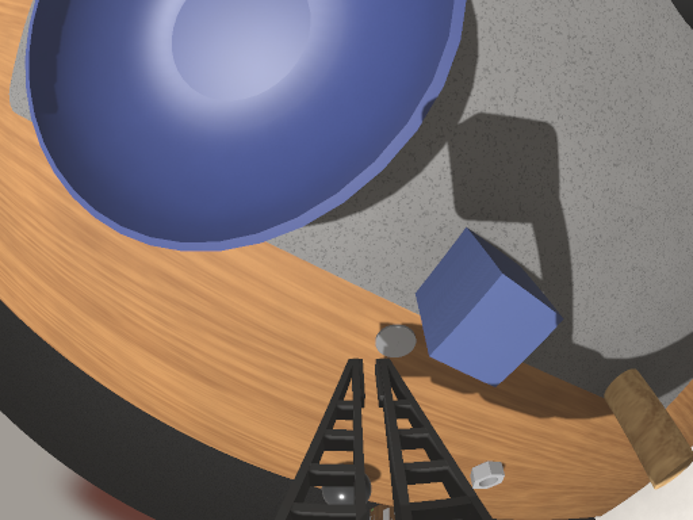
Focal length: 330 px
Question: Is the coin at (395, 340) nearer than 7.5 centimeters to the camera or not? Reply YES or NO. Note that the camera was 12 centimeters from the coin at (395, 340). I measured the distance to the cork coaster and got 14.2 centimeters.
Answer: NO.

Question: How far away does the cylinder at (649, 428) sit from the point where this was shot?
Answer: 9.4 centimeters from the camera.

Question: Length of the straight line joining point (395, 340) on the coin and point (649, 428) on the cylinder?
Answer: I get 13.8 centimeters.

